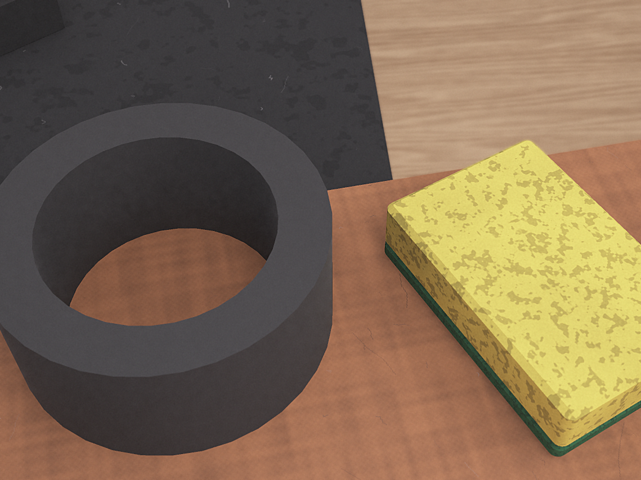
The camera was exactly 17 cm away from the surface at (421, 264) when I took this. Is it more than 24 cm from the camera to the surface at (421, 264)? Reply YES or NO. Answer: NO
